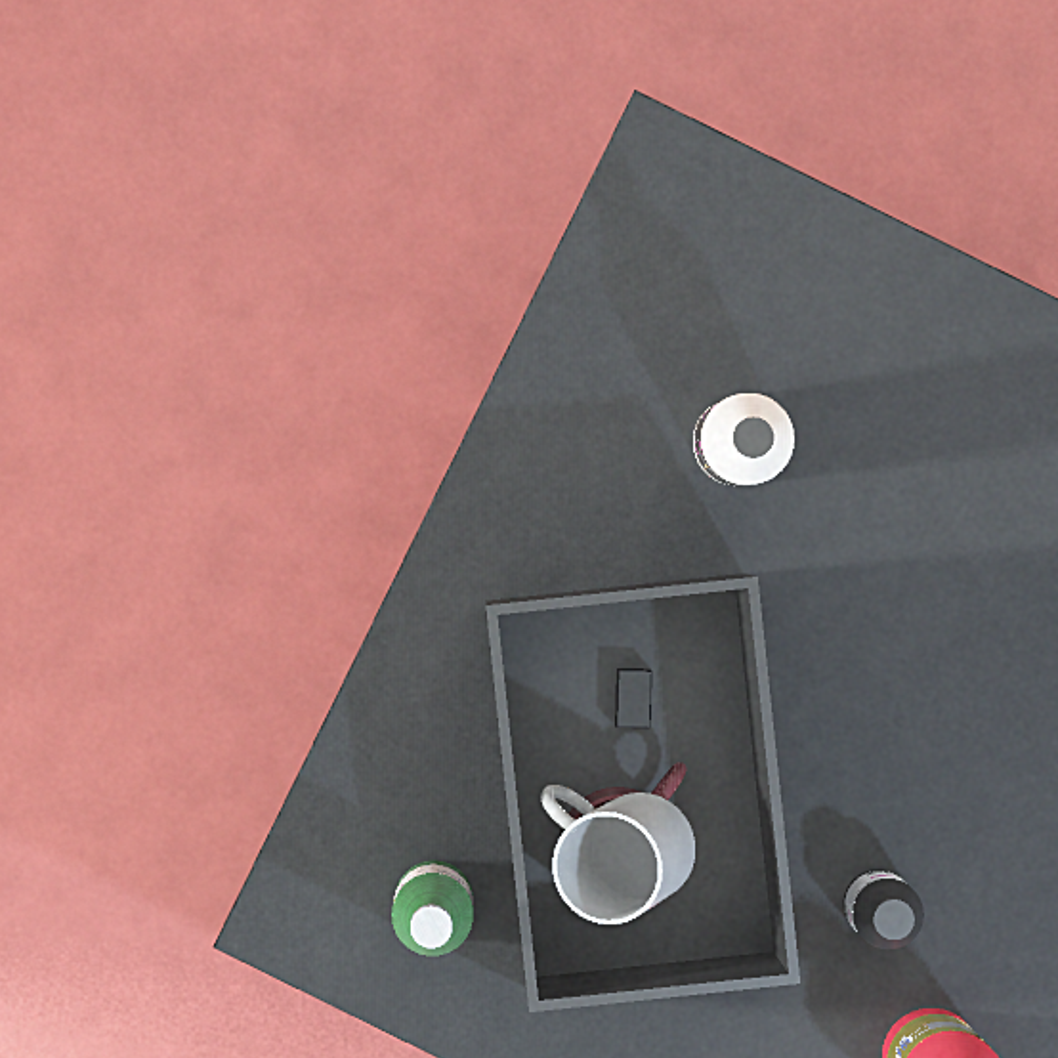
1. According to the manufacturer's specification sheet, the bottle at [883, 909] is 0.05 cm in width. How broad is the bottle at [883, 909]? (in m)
That 0.05 cm doesn't fit this picture. I'd estimate 0.05m.
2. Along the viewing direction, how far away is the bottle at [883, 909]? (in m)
approx. 3.29m
